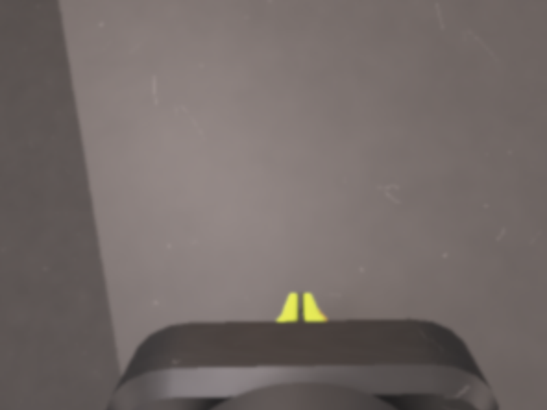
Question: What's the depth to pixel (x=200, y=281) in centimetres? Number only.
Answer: 44.6

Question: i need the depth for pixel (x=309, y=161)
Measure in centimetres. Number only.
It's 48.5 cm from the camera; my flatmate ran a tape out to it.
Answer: 48.5

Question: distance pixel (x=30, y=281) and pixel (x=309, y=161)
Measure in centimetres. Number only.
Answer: 130.7

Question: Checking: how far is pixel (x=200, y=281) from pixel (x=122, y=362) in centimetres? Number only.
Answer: 11.2

